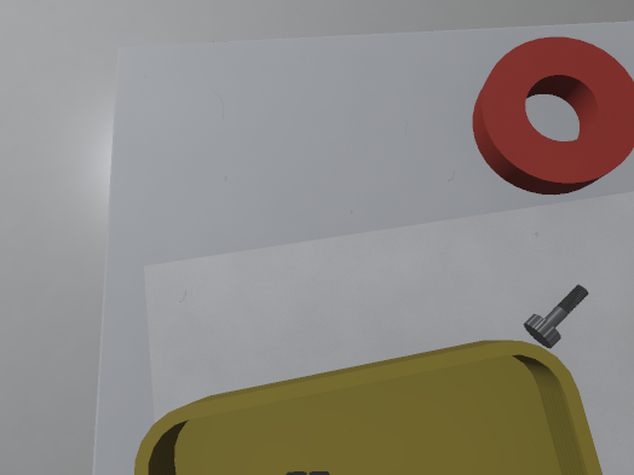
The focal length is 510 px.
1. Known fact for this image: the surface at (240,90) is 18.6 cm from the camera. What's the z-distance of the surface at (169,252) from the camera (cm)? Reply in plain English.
It's 17.7 cm away.
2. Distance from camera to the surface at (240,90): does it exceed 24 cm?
no
